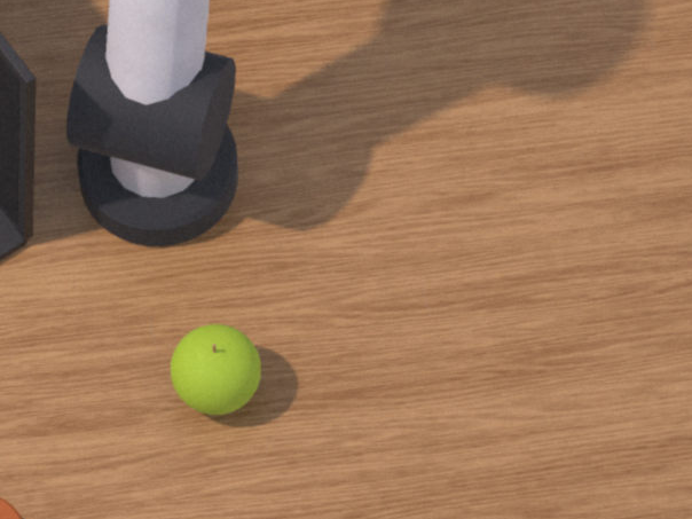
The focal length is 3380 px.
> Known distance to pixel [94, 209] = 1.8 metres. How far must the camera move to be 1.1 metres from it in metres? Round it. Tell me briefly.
That would be 0.7 metres.
